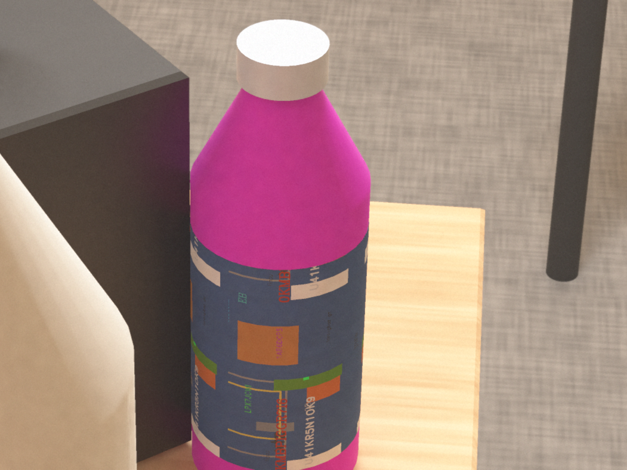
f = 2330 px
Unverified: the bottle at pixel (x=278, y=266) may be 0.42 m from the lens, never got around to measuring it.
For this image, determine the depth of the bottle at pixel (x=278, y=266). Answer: 0.766 m.
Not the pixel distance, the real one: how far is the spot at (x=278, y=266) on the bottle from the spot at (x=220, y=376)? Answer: 0.055 m.
